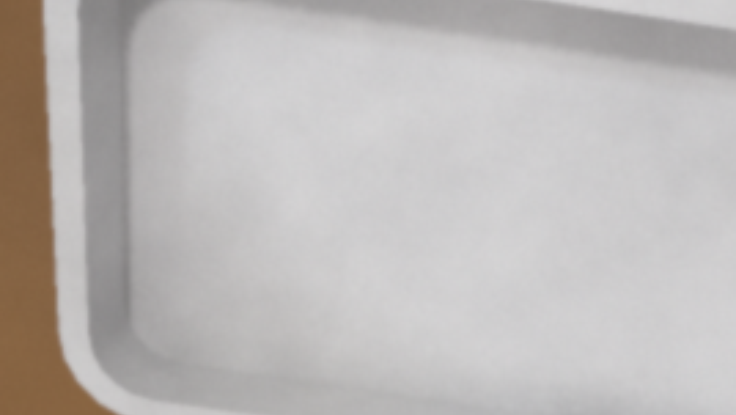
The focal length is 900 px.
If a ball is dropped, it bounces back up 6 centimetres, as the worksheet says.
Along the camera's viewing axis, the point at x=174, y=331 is 26 centimetres out.
